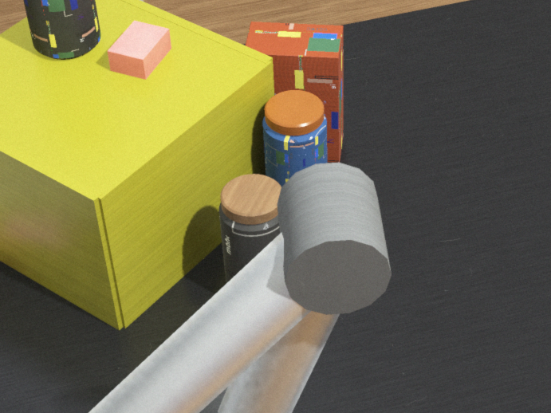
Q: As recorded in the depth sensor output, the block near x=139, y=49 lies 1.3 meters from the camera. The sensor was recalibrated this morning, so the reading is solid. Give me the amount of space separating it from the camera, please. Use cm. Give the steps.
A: Distance = 130.0 cm, as given
There's nothing to calculate: the depth is 130.0 cm.
